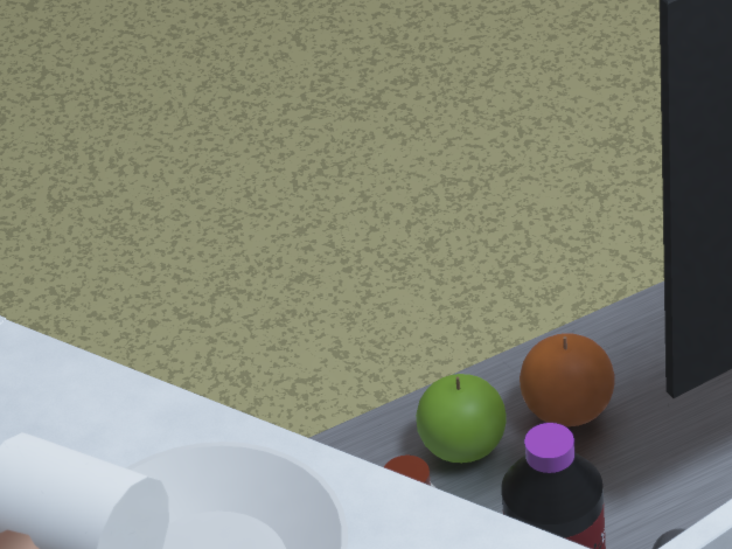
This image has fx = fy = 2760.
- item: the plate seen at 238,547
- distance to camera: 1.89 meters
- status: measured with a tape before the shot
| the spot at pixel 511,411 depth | 2.61 meters |
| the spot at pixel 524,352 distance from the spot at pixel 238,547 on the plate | 0.82 meters |
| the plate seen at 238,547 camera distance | 1.89 meters |
